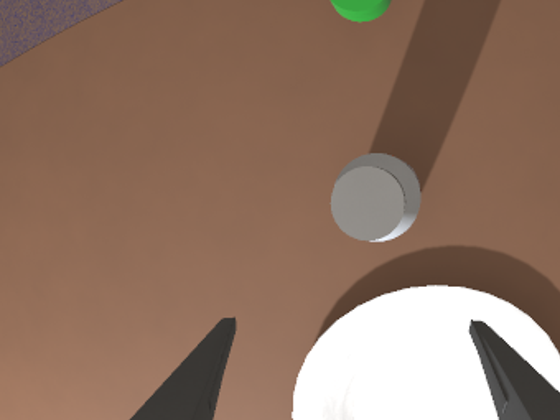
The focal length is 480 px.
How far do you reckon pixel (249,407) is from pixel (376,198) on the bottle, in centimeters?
25
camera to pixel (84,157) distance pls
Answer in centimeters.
38.9
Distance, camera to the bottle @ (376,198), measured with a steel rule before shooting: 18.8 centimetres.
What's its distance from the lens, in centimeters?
18.8
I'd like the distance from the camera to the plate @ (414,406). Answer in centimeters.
32.3
